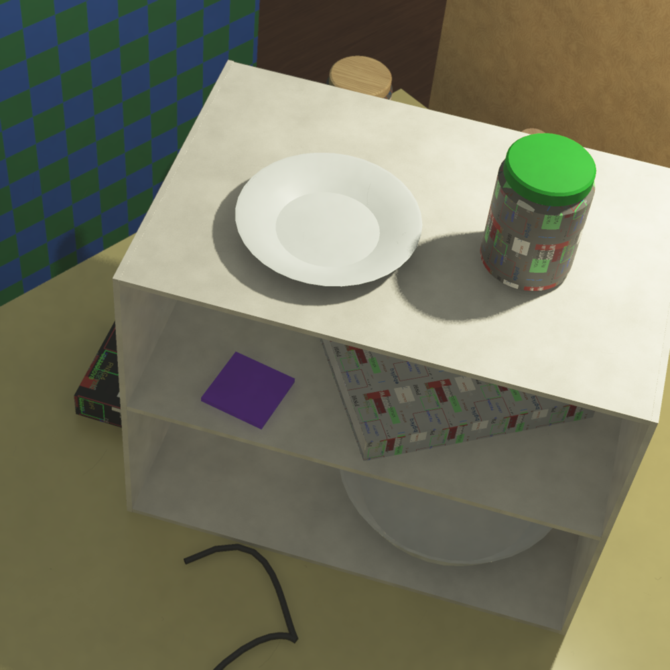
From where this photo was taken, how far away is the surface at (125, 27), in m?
About 1.88 meters
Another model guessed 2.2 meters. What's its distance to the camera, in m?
About 1.88 meters
